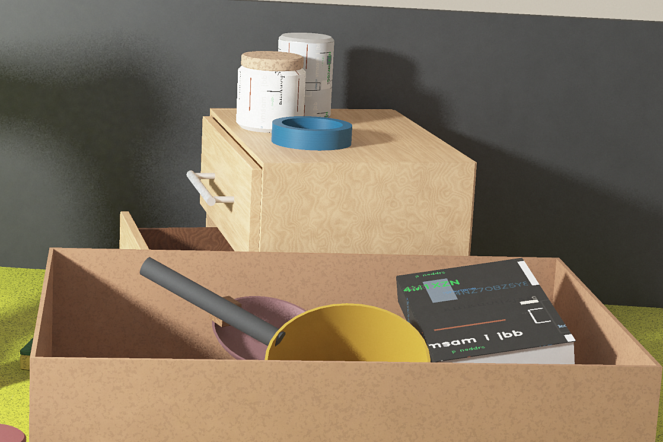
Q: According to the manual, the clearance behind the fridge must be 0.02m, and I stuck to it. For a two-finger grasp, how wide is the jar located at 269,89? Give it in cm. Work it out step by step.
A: Depth ≈ 215.0 cm
Edges: (237, 90), (304, 93)
Apparent size = √((304 − 237)² + (93 − 90)²) = 67 px
Focal length ≈ 1680 px
Physical size = depth × apparent size / focal length = 215.0 × 67 / 1680 = 8.6 cm
